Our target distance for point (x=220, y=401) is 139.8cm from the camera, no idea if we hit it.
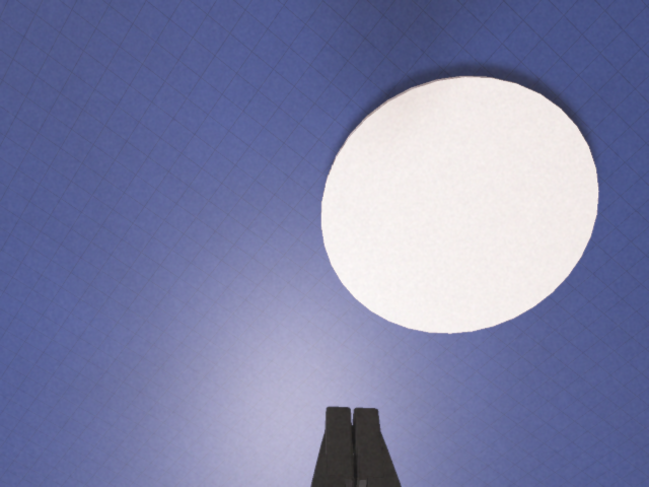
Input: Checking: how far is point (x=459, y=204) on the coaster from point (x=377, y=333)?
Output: about 6.6cm
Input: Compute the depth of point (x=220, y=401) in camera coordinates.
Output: about 23.2cm
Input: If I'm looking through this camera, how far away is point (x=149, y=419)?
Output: about 23.8cm
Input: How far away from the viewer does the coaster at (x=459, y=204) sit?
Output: about 18.4cm
